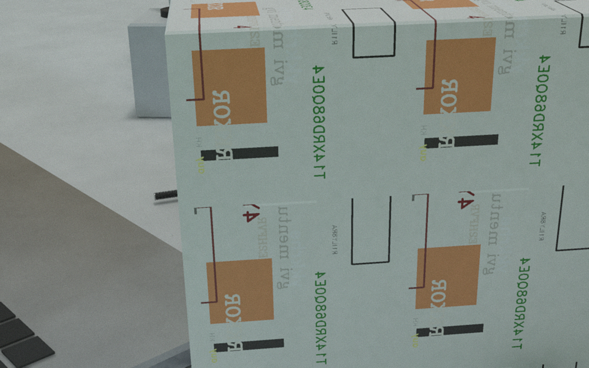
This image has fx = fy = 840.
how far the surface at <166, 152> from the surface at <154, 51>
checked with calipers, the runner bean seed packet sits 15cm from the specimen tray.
9.2cm
